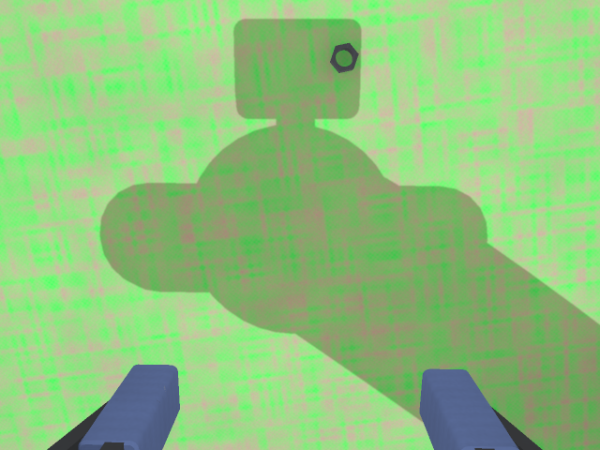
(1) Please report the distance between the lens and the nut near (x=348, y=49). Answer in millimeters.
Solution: 173
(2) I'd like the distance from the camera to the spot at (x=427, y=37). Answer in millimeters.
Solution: 176
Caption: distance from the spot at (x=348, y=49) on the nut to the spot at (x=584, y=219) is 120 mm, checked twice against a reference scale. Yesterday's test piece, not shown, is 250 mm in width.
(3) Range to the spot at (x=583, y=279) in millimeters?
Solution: 190
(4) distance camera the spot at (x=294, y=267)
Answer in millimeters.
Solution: 189
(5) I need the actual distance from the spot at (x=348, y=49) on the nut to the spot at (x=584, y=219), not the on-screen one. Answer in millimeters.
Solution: 120
